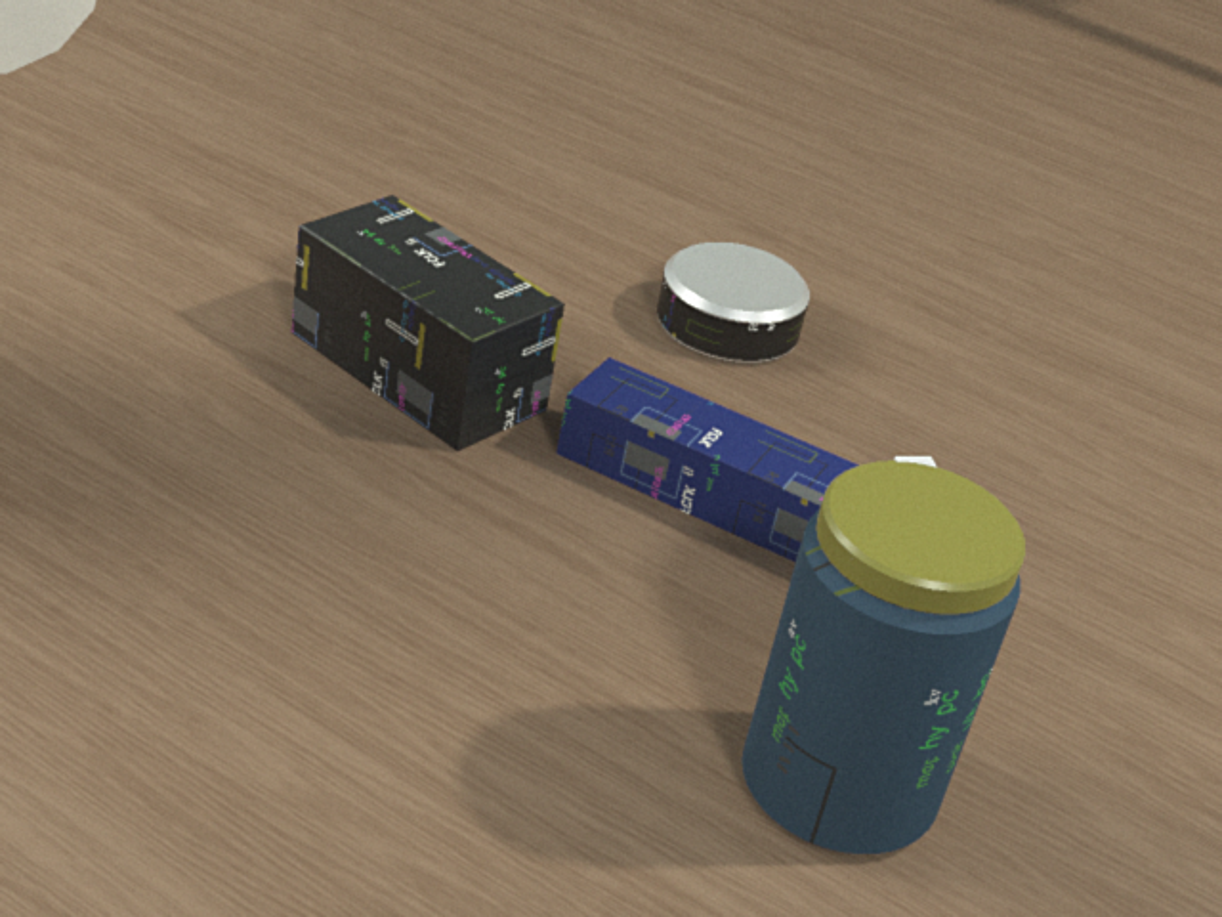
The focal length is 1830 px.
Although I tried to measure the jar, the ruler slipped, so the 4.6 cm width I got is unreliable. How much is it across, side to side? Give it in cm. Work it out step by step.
Distance from the camera ≈ 71.3 cm
Endpoints: (780, 623), (983, 691)
Apparent size = √((983 − 780)² + (691 − 623)²) = 214 px
Actual size = distance from the camera × apparent size / focal length = 71.3 × 214 / 1830 = 8.3 cm
